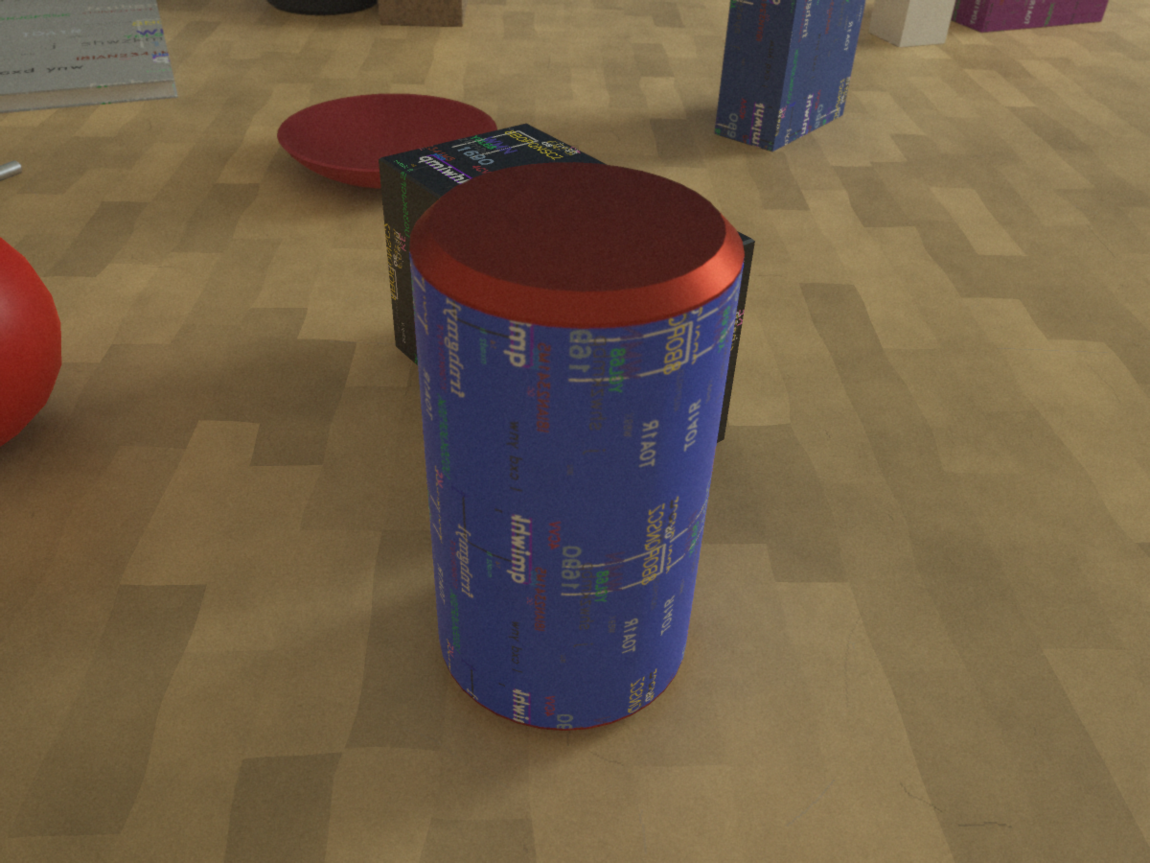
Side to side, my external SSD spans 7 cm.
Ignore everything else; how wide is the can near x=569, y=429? ~6.2 cm.
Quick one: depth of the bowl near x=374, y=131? ~54.2 cm.
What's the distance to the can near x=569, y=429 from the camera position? ~18.2 cm.
